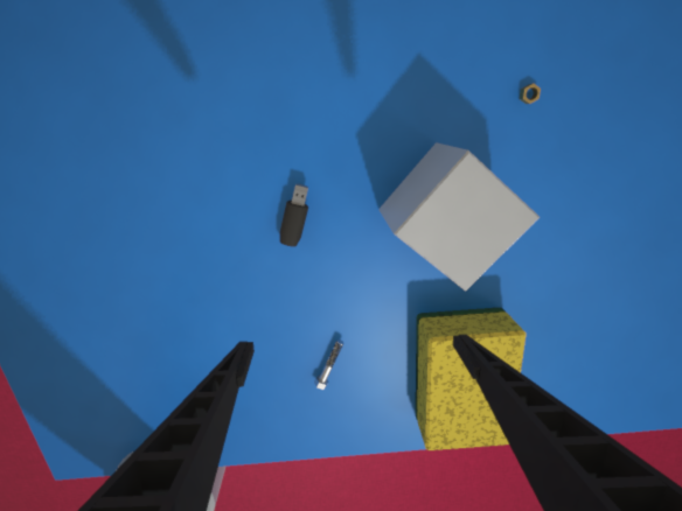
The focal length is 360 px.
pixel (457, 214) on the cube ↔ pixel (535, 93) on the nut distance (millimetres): 98
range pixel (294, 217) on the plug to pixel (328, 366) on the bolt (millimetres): 120
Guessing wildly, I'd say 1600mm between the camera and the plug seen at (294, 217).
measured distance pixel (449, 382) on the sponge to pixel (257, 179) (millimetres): 187
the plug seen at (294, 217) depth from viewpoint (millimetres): 226
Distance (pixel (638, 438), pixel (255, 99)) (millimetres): 1826
